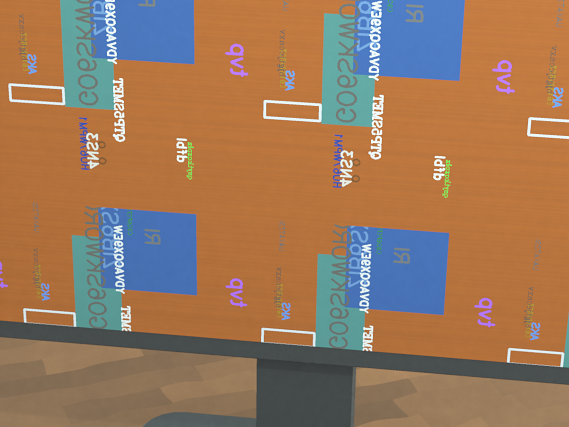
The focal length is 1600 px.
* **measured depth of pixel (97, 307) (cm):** 89
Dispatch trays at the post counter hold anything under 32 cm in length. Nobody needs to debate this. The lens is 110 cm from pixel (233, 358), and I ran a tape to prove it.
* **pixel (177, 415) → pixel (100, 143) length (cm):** 24
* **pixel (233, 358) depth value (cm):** 110
